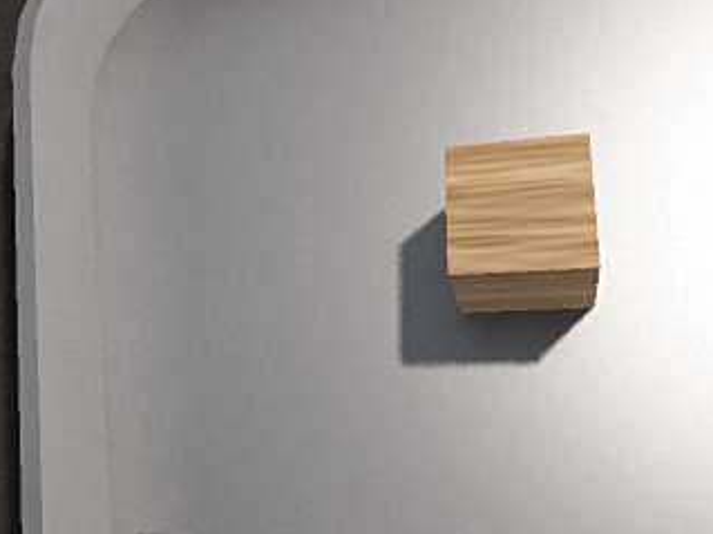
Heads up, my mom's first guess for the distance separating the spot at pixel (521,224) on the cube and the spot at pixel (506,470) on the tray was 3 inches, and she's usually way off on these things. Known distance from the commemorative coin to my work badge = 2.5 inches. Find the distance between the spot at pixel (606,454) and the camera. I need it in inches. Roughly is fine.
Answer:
The spot at pixel (606,454) has a depth from the camera of 8 inches.
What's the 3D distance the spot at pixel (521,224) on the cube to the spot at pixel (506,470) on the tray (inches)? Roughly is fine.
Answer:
Measured in 3D, the distance from the spot at pixel (521,224) on the cube to the spot at pixel (506,470) on the tray is 2 inches.
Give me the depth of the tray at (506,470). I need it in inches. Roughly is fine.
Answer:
The distance between the lens and the tray at (506,470) is 8 inches.
